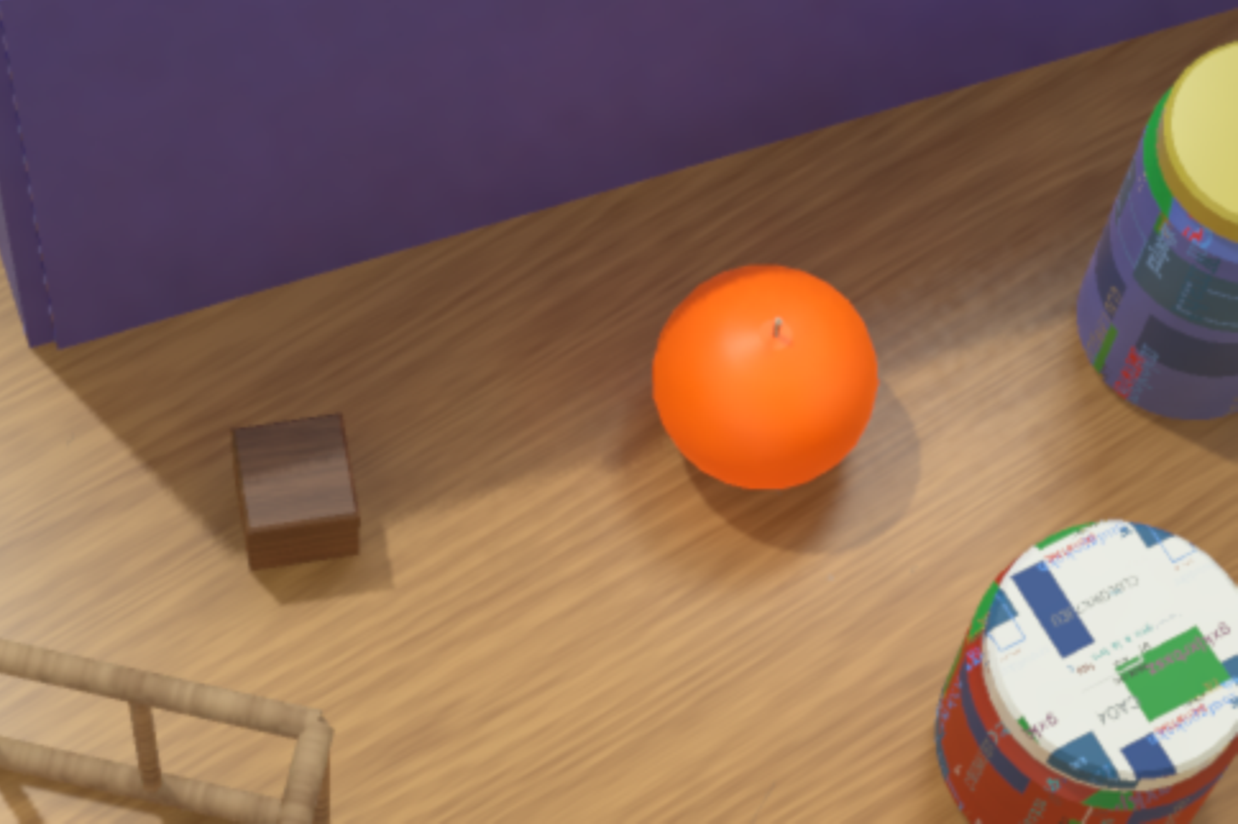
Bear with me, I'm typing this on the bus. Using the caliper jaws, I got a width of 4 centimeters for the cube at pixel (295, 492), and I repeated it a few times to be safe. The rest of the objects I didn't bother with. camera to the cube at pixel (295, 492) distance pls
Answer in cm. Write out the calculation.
Physical size ≈ 4.0 cm, as given
Edges: (238, 500), (352, 483)
Size in the image = √((352 - 238)² + (500 - 483)²) = 115 px
Focal length ≈ 3760 px
Distance = focal length · physical size / size in the image = 3760 · 4.0 / 115 = 130.8 cm
